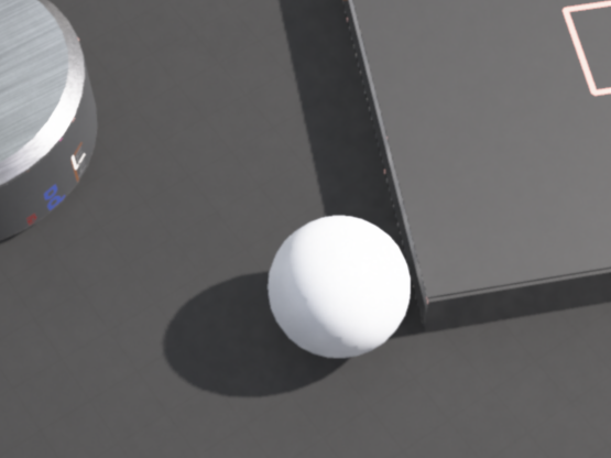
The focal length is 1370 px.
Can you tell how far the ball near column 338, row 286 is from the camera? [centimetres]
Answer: 36.7 centimeters
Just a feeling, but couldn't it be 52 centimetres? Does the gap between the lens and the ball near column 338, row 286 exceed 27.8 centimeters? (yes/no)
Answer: yes
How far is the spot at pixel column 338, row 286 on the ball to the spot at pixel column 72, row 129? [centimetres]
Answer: 9.8 centimeters
